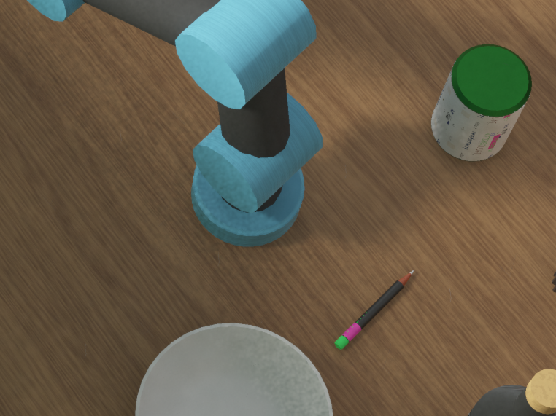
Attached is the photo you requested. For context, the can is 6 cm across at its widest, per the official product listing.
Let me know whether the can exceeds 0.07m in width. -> no
